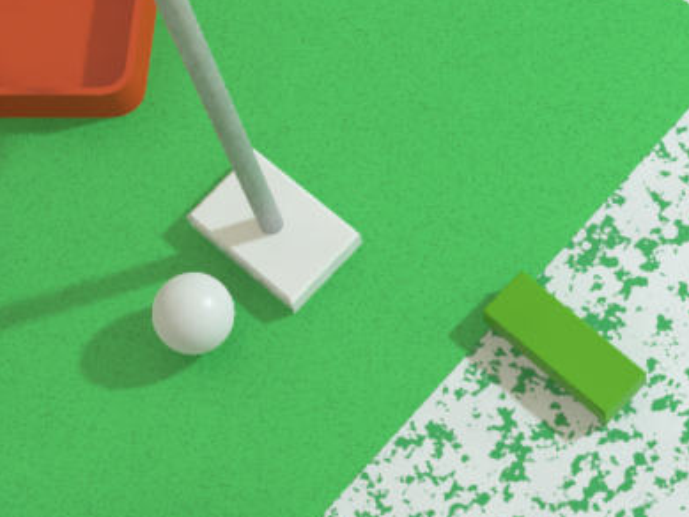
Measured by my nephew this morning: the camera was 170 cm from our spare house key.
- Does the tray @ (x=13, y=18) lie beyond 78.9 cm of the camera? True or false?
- True.
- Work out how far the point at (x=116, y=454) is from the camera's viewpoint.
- About 95.4 cm.
